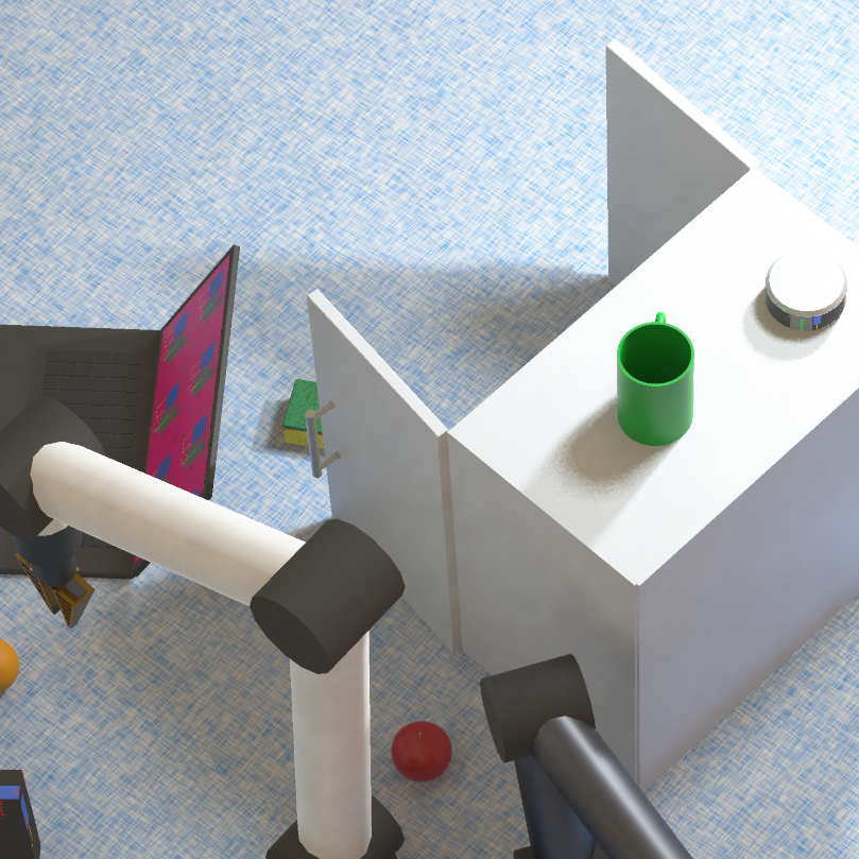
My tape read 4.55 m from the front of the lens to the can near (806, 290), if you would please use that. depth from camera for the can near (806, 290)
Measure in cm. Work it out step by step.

Distance ≈ 455.0 cm (from the question)
Answer: 455.0 cm
